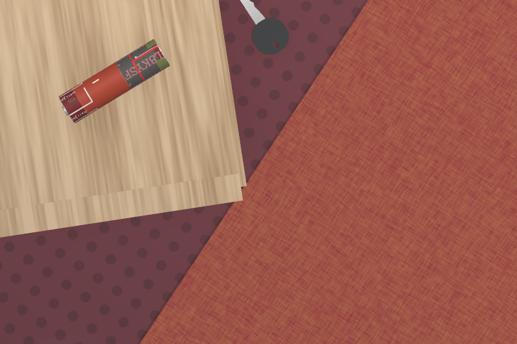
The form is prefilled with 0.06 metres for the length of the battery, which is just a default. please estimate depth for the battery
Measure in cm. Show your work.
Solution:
True span ≈ 6.6 cm
Edge pixels: (64, 111), (162, 52)
Span in the image = √((162 - 64)² + (111 - 52)²) = 114 px
Focal length ≈ 2590 px
Depth = focal length × true span / span in the image = 2590 × 6.6 / 114 = 149.9 cm
